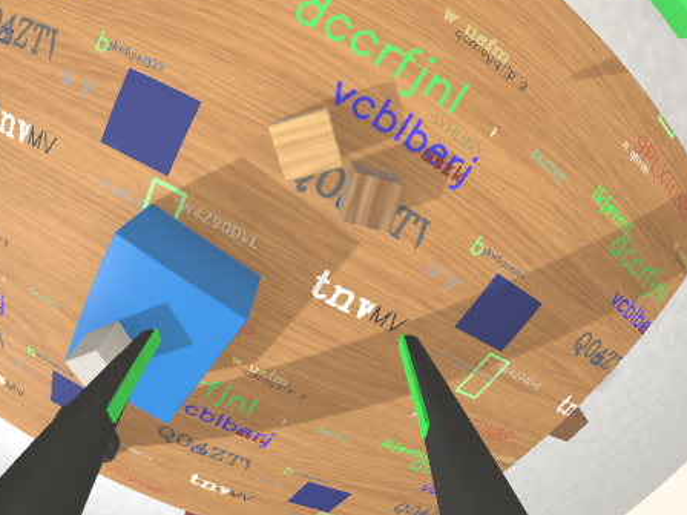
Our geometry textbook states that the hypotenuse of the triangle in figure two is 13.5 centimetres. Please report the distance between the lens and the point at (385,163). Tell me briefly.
The point at (385,163) sits 26.8 centimetres from the camera.
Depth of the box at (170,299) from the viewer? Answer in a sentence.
The camera sees the box at (170,299) at a depth of 23.4 centimetres.
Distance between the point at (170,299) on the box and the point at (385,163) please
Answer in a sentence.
Between the point at (170,299) on the box and the point at (385,163), the distance is 17.2 centimetres.
